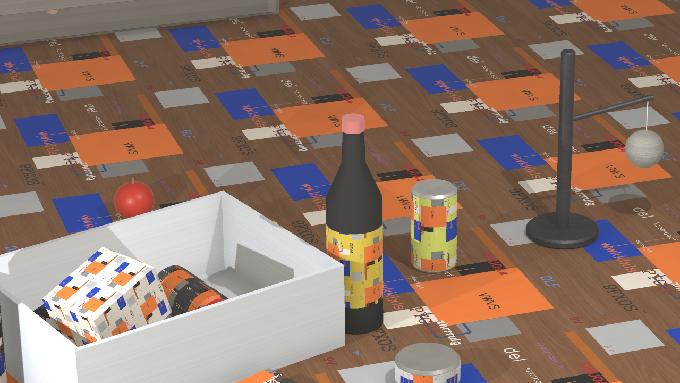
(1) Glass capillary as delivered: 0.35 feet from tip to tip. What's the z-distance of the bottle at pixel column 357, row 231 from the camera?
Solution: Roughly 9.1 feet.
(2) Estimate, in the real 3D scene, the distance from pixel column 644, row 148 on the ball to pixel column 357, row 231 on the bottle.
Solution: Roughly 1.7 feet.
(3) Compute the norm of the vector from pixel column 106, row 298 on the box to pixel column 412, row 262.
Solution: Roughly 1.9 feet.
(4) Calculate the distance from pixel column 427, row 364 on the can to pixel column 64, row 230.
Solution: Roughly 2.4 feet.
